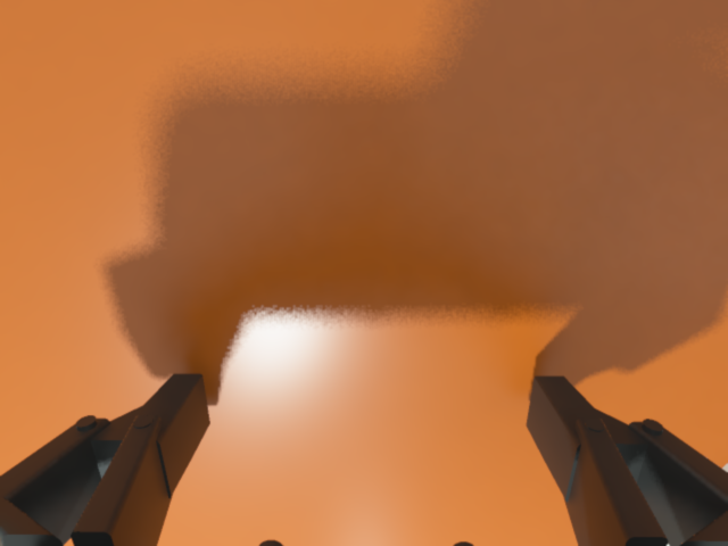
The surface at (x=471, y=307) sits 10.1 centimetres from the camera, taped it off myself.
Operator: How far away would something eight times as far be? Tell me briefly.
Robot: It works out to 80.8 centimetres.
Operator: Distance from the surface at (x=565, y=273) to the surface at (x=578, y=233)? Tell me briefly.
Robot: I get 1 centimetre.
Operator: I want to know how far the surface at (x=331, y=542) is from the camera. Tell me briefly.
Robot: 13.8 centimetres from the camera.
